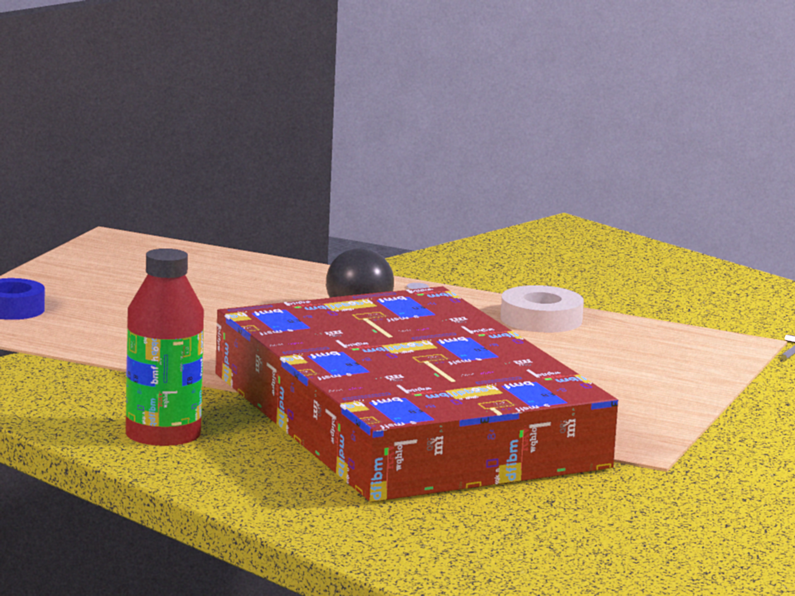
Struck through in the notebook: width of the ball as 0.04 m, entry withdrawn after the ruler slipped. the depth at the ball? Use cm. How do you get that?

Actual size ≈ 5.2 cm
Endpoints: (327, 274), (390, 267)
Size in the image = √((390 - 327)² + (274 - 267)²) = 63 px
Focal length ≈ 2830 px
Depth = focal length · actual size / size in the image = 2830 · 5.2 / 63 = 233.6 cm
